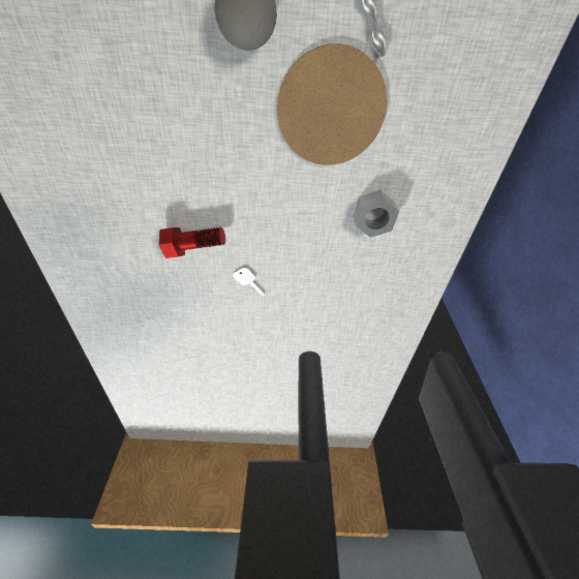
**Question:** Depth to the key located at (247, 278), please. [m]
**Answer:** About 0.416 metres.

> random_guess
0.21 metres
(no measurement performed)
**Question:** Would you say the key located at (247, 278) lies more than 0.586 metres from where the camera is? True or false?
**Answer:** False

